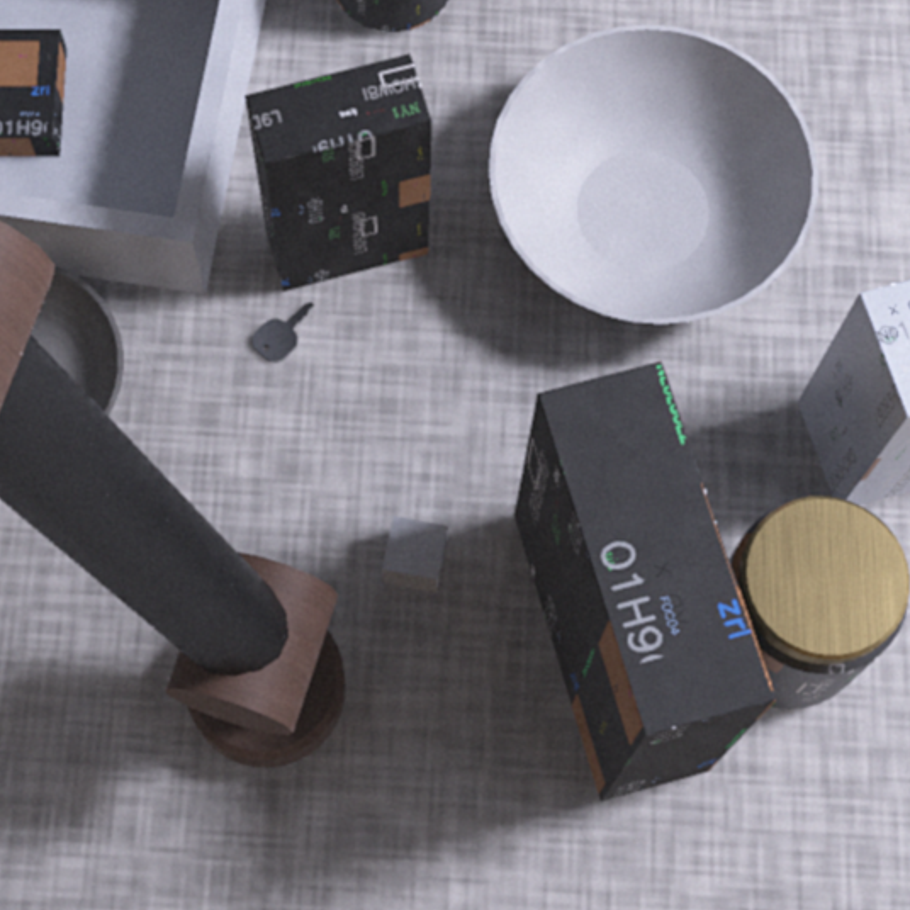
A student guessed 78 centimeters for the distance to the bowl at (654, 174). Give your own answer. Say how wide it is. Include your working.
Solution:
Distance: about 113.7 cm
Edges: (541, 61), (765, 286)
Apparent size = sqrt((765 - 541)^2 + (286 - 61)^2) = 317 px
Focal length: about 2030 px
Actual size = distance * apparent size / focal length = 113.7 * 317 / 2030 = 17.8 cm
